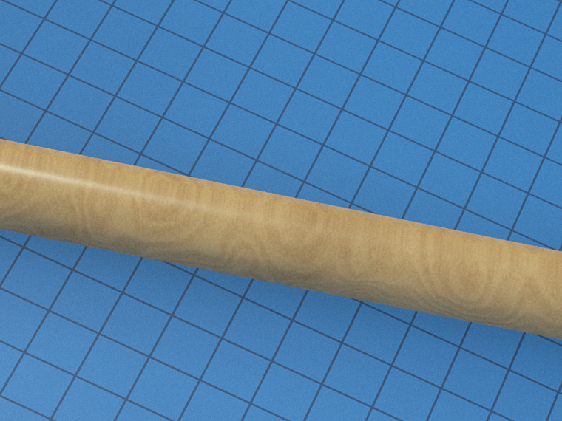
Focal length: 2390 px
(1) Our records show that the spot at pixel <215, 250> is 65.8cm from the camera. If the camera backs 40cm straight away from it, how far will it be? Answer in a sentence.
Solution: That would be 105.8cm.
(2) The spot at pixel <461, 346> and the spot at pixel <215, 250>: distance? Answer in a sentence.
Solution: As the crow flies, the spot at pixel <461, 346> to the spot at pixel <215, 250> is 7.7cm.
